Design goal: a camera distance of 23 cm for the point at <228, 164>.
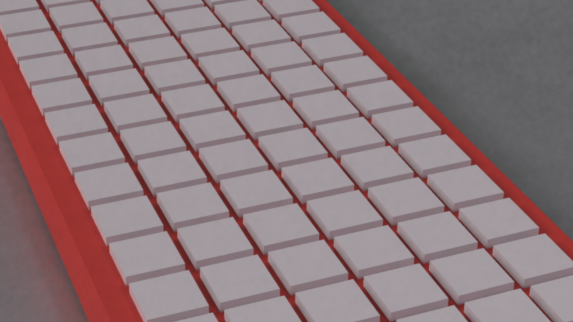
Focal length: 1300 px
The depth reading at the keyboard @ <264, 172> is 37.8 cm.
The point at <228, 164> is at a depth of 38.1 cm.
